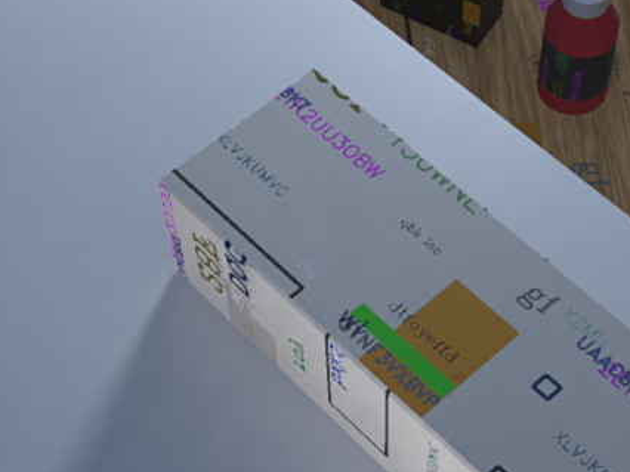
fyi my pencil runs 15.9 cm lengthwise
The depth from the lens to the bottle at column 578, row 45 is 101.2 cm.
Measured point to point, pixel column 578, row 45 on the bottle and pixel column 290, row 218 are 69.8 cm apart.
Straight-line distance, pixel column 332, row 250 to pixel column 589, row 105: 75 cm.
